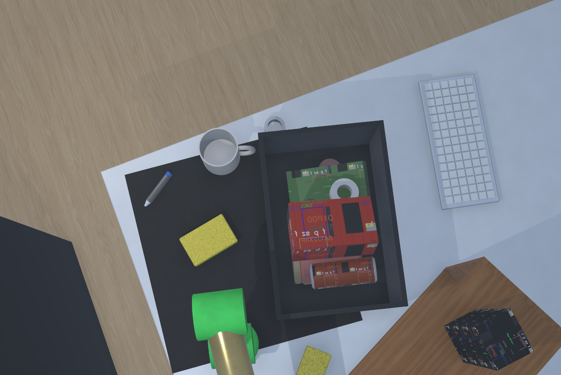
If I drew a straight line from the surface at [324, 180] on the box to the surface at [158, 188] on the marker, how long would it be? 0.37 m
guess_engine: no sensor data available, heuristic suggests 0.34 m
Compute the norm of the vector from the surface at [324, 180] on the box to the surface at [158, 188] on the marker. 0.37 m
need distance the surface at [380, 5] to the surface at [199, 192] 1.17 m
